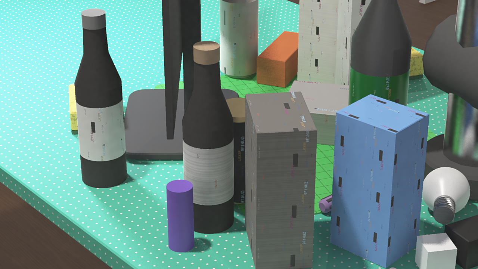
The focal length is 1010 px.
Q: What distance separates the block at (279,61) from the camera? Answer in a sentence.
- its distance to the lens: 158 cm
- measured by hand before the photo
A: You said it's 158 cm.
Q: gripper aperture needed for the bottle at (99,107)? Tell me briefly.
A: 5.9 cm
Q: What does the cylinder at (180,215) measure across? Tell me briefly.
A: 3 cm wide.
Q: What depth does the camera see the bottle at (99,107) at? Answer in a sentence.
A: That's 126.2 cm.
